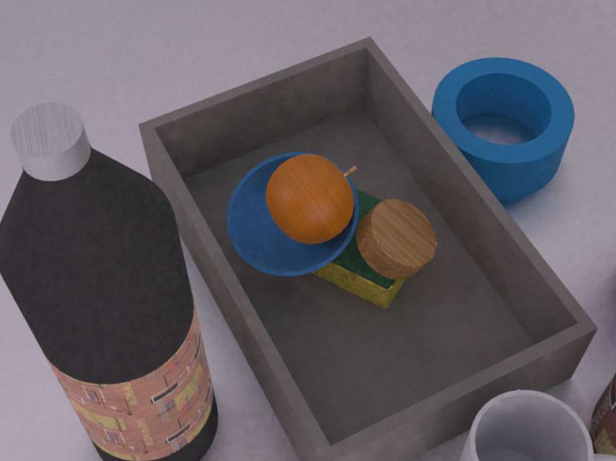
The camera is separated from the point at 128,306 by 44 cm.
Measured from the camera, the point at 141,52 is 84 cm away.
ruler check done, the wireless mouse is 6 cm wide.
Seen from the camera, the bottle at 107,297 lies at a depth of 43 cm.
